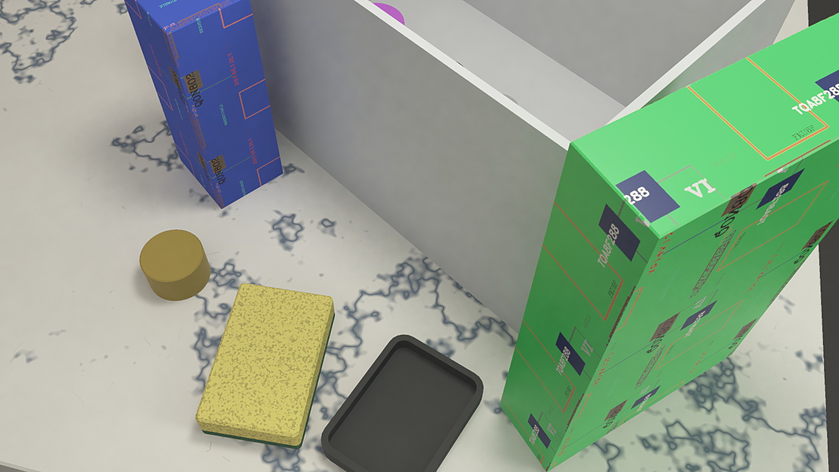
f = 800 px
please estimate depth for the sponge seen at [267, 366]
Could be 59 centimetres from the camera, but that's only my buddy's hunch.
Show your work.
Real size: about 7.6 cm
Opposite edges: (217, 352), (318, 378)
Apparent size = sqrt((318 - 217)^2 + (378 - 352)^2) = 104 px
Depth = focal length * real size / apparent size = 800 * 7.6 / 104 = 58.5 cm
